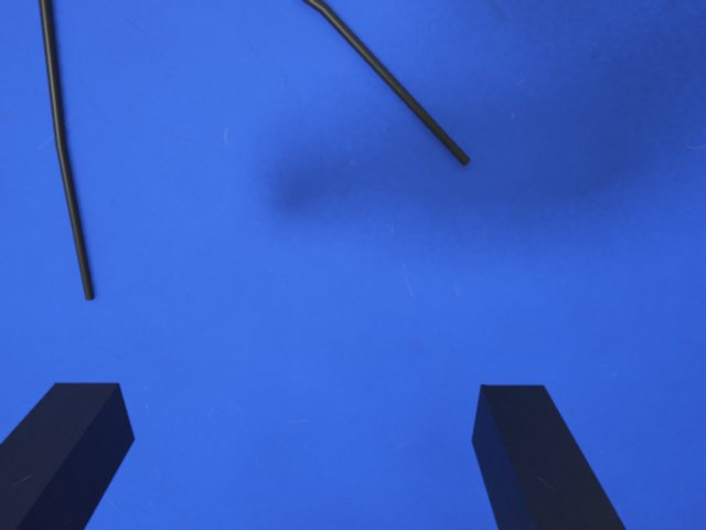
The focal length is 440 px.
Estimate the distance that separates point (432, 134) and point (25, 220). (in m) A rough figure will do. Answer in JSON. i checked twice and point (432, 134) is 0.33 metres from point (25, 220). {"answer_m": 0.33}
